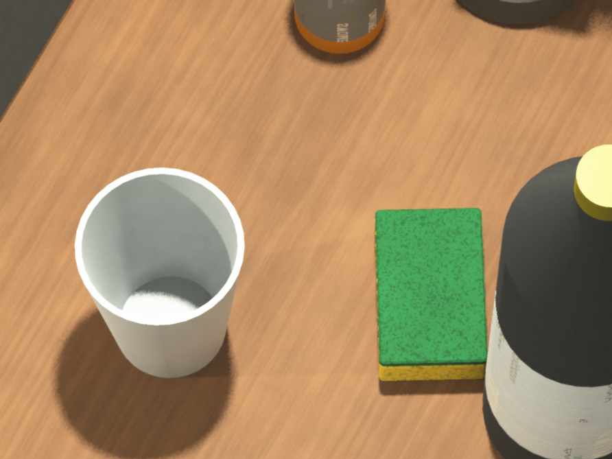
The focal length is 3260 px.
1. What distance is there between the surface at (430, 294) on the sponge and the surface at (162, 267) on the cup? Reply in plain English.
Straight-line distance, the surface at (430, 294) on the sponge to the surface at (162, 267) on the cup: 0.14 meters.
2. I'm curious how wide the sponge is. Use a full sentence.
The true width of the sponge is 0.06 meters.
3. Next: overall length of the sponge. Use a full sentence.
The true length of the sponge, not its pixel size, is 0.09 meters.
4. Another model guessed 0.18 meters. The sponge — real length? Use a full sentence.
Along its longest axis, the sponge measures 0.09 meters.
